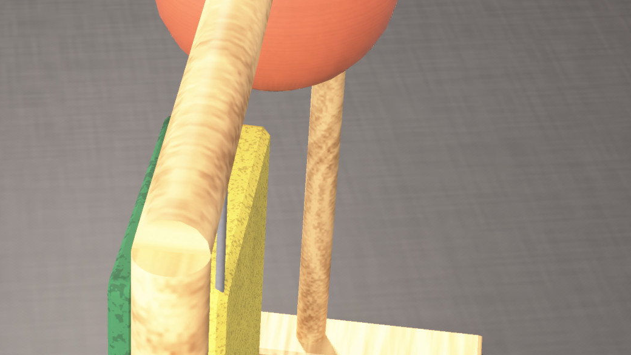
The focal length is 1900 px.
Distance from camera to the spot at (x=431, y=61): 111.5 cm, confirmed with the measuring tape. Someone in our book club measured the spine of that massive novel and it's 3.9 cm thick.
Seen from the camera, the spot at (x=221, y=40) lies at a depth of 37.2 cm.
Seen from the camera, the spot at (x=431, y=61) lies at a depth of 111.5 cm.
